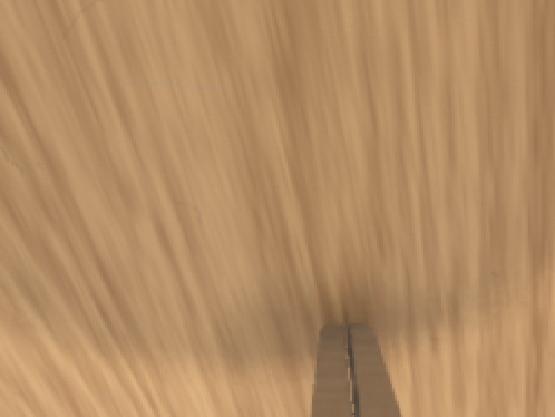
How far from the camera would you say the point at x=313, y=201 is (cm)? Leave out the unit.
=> 11.2
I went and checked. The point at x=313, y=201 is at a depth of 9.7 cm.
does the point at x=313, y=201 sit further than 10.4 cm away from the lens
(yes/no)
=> No
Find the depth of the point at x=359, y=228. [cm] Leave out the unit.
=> 10
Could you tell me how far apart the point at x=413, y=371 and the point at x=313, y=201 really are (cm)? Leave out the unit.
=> 3.2
